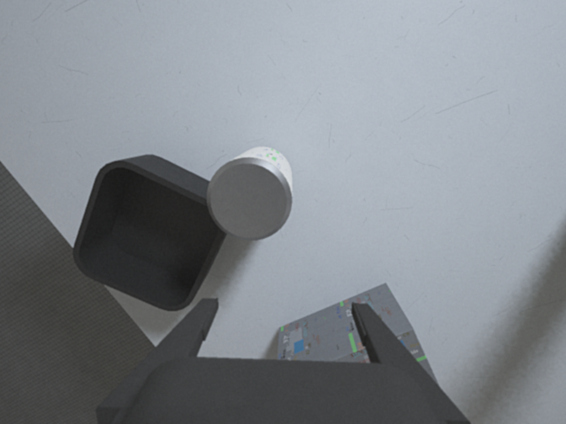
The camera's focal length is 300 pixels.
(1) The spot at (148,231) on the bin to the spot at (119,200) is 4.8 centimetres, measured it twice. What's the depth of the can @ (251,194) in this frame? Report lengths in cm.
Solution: ~22.7 centimetres
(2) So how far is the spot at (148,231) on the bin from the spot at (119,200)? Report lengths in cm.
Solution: 4.8 centimetres
